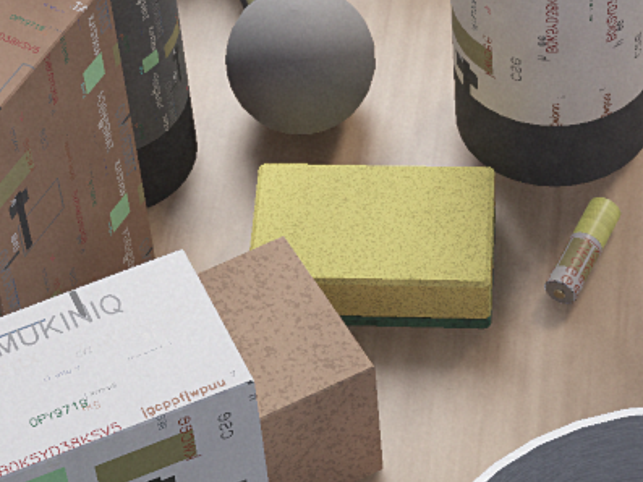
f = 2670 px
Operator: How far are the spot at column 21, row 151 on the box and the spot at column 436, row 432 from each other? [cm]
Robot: Close to 21.5 cm.
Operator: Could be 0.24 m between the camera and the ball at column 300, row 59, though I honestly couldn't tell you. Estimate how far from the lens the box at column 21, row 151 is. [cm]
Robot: It's about 100.7 cm away.
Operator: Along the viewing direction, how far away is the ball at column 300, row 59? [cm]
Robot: Its depth is about 115.5 cm.
